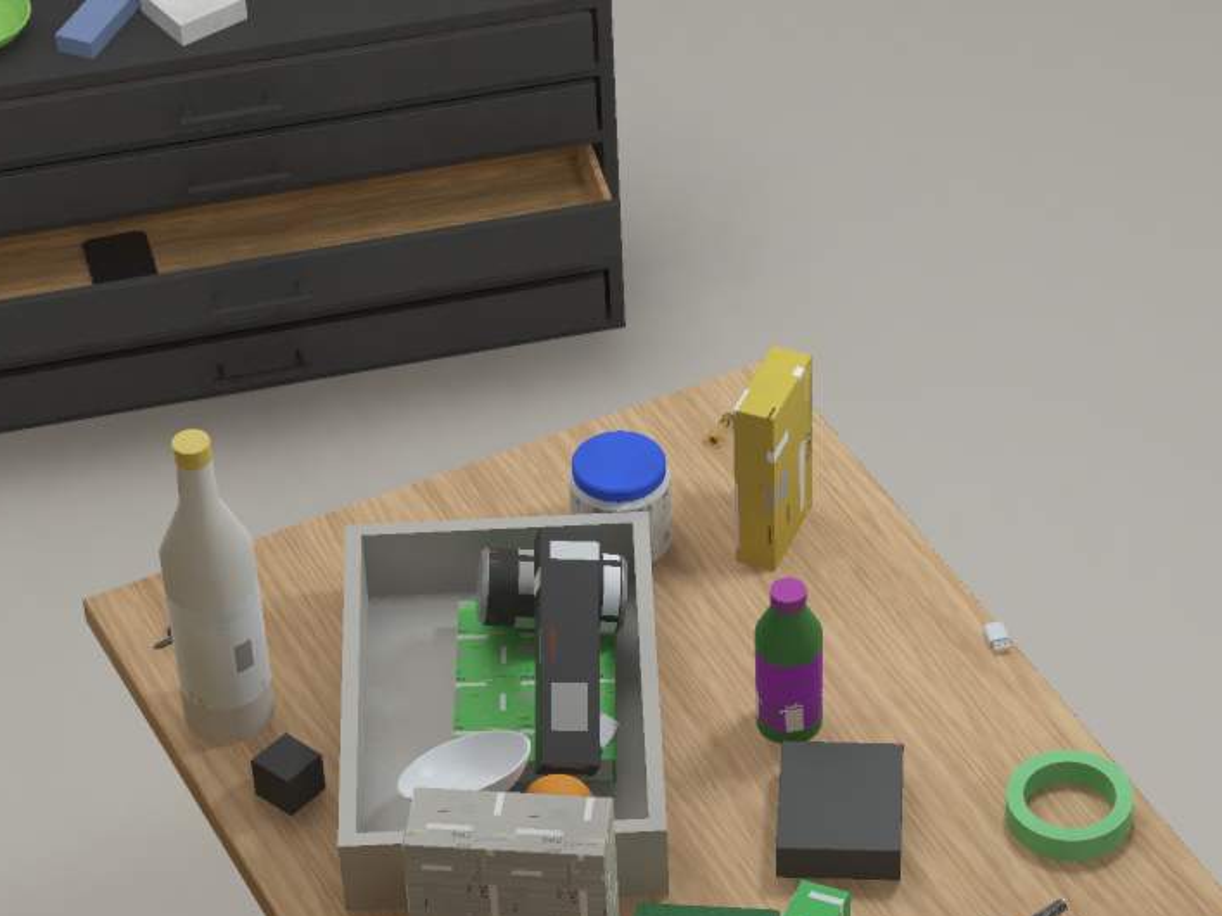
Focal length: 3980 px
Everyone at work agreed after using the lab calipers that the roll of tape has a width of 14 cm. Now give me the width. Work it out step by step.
Real size = 14.0 cm (your figure)
There's nothing to calculate: the width is 14.0 cm.
